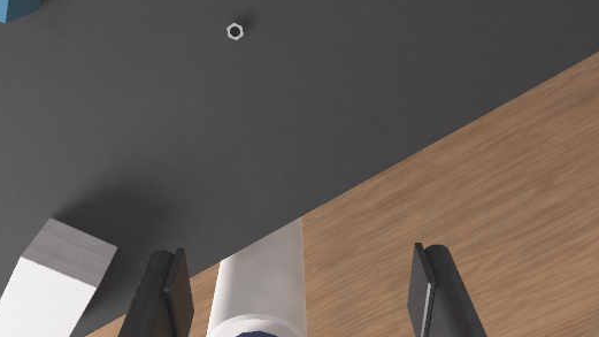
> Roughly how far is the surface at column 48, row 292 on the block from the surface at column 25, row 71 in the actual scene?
approx. 0.155m
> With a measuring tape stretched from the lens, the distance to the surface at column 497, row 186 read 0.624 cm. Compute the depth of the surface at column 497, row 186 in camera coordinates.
0.624 cm can't be right. It looks like about 0.624m.
